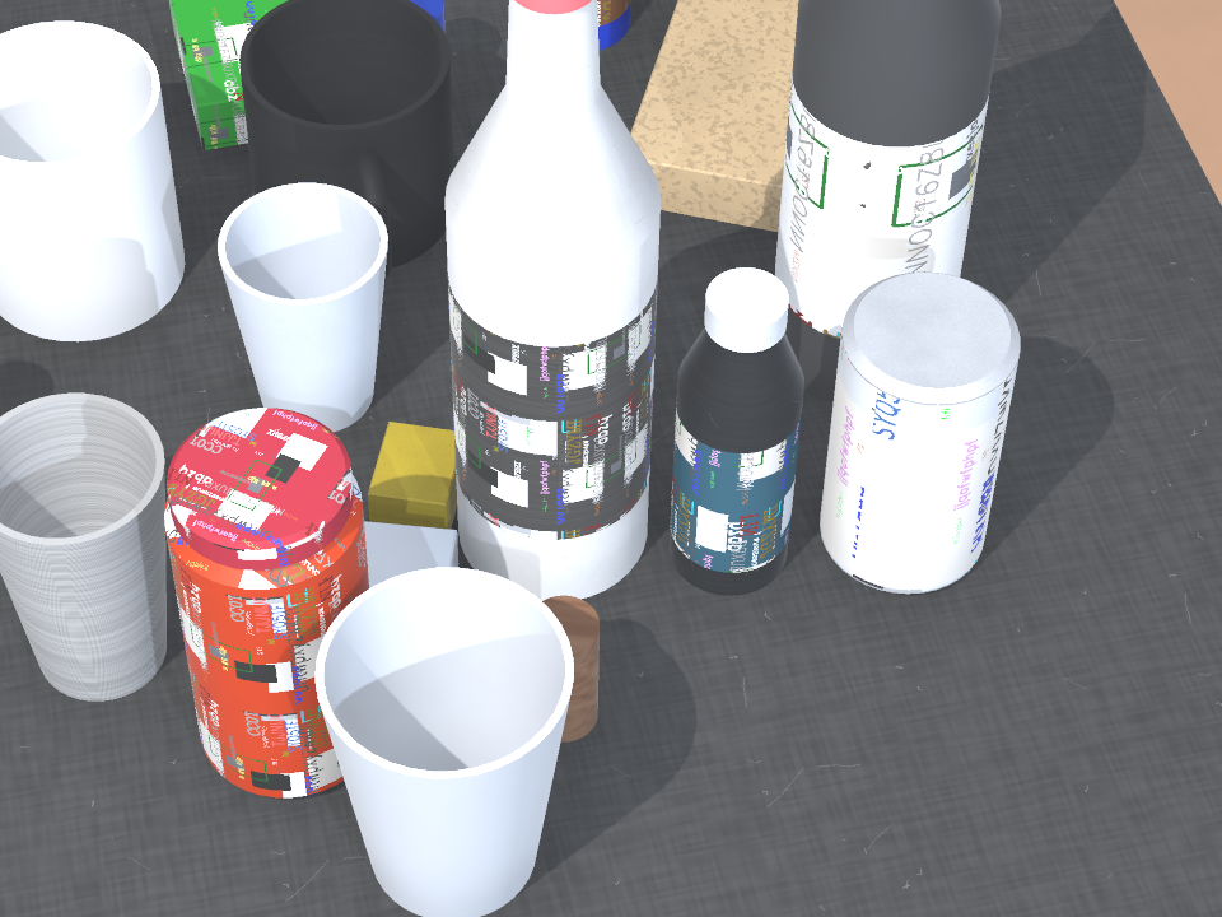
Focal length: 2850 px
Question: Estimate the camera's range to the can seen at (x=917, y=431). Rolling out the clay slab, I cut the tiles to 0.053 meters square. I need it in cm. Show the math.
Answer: Real size ≈ 6.4 cm
Edge pixels: (831, 416), (1000, 448)
Size in pixels = √((1000 − 831)² + (448 − 416)²) = 172 px
Depth = focal length × real size / size in pixels = 2850 × 6.4 / 172 = 106.0 cm
